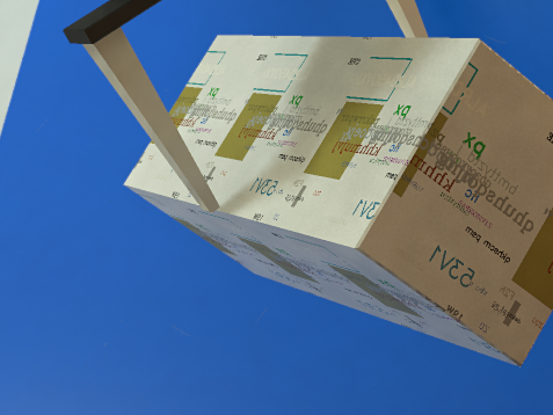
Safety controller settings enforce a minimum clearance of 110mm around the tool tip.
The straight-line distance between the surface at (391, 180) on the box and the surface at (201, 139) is 153mm.
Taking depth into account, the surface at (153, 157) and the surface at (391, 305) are 150mm apart.
